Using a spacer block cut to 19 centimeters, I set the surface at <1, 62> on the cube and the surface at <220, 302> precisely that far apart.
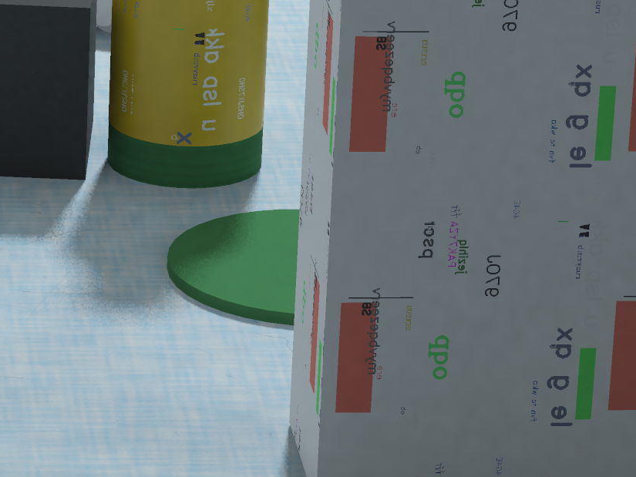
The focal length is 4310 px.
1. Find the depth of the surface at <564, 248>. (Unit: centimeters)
About 160.5 centimeters.
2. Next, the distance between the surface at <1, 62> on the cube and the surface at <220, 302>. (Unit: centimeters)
19 centimeters.
